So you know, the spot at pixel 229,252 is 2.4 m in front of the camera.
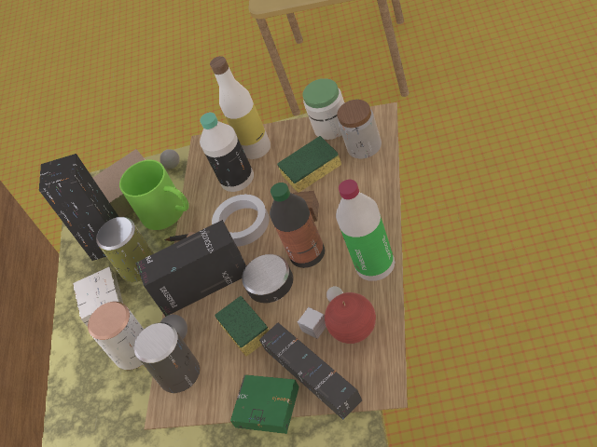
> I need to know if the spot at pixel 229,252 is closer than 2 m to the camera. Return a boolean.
False
